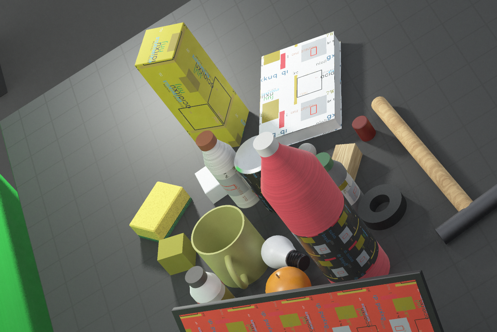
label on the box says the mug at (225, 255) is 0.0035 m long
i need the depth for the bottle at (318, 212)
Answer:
2.11 m
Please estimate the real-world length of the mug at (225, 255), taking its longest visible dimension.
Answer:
0.0035 m can't be right. It looks like about 0.12 m.
